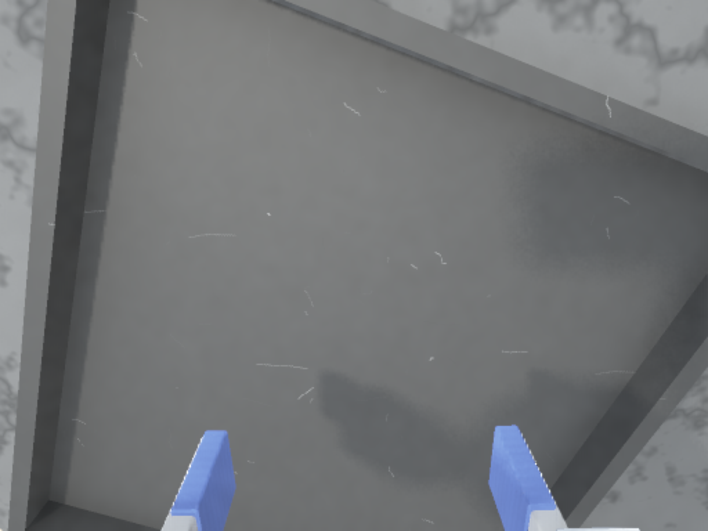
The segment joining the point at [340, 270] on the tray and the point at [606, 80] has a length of 10.8 centimeters.
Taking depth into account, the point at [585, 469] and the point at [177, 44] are 22.4 centimeters apart.
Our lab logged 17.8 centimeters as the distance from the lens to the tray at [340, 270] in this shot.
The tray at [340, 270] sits 17.8 centimeters from the camera.
